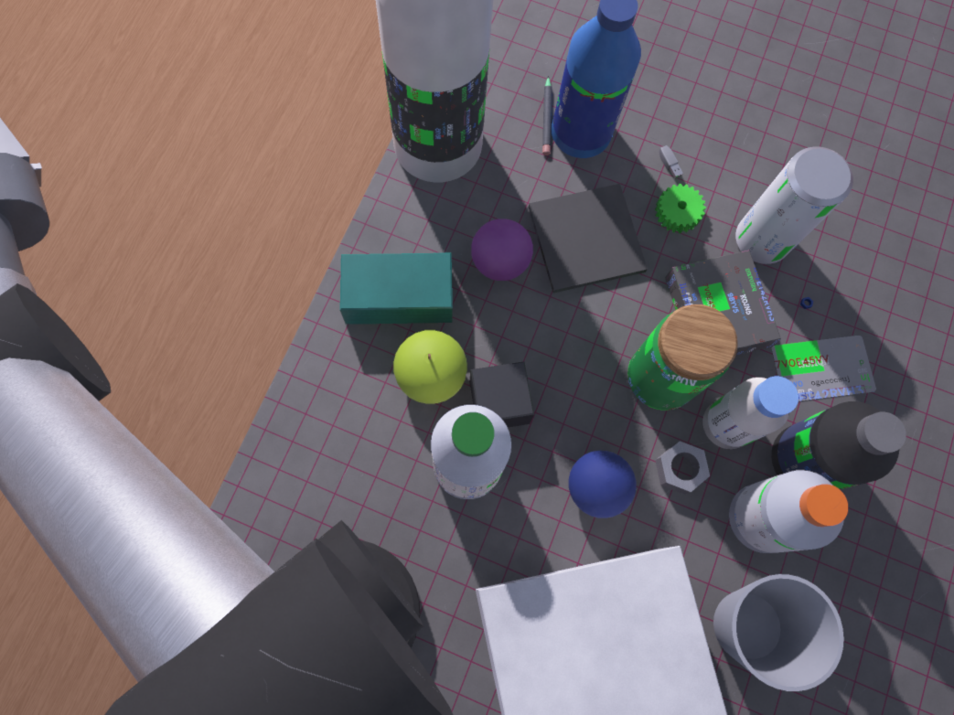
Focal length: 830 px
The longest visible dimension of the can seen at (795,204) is 12.2 cm.
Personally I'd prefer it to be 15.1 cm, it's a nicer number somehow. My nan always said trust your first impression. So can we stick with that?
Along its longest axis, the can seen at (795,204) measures 12.2 cm.
